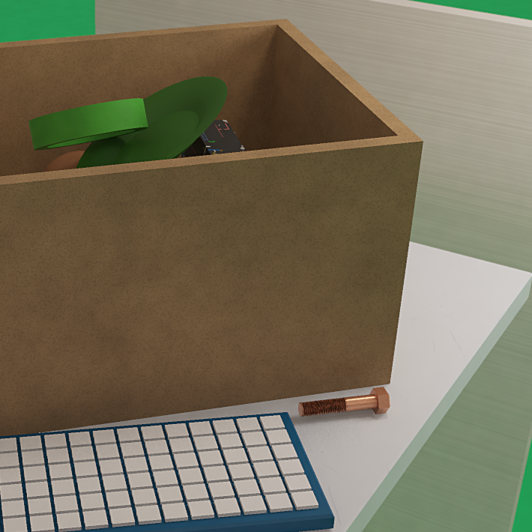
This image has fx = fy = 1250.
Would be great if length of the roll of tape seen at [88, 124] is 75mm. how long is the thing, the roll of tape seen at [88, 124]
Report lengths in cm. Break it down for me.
Depth ≈ 103.3 cm
Edge pixels: (31, 135), (144, 112)
Span in the image = sqrt((144 - 31)^2 + (135 - 112)^2) = 115 px
True span = depth * span in the image / focal length = 103.3 * 115 / 1250 = 9.5 cm
